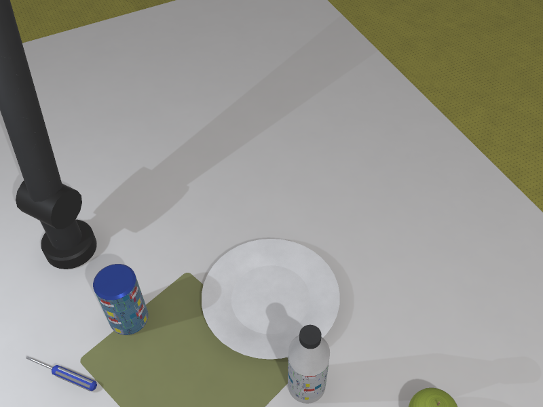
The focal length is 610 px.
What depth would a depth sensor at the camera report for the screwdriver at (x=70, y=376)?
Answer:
Approx. 953 mm
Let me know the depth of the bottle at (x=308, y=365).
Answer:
Approx. 840 mm
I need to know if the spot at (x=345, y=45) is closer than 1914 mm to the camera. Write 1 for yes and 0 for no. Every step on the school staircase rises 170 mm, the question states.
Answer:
1
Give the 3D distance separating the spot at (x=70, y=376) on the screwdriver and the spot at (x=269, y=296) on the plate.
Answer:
Approx. 345 mm
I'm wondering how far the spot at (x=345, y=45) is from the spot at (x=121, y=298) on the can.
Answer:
Approx. 900 mm
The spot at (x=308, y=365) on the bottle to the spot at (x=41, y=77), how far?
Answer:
Approx. 1003 mm
